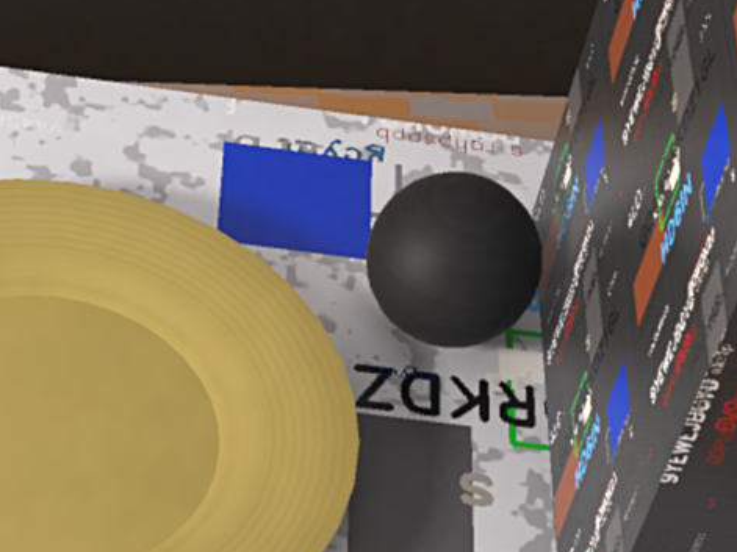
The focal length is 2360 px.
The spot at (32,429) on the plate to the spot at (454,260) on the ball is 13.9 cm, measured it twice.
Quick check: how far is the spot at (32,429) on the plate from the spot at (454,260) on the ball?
Taking depth into account, the spot at (32,429) on the plate and the spot at (454,260) on the ball are 13.9 cm apart.
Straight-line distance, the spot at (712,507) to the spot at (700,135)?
Going straight from the spot at (712,507) to the spot at (700,135) covers 9.7 cm.
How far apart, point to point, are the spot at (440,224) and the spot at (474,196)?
Going straight from the spot at (440,224) to the spot at (474,196) covers 1.5 cm.
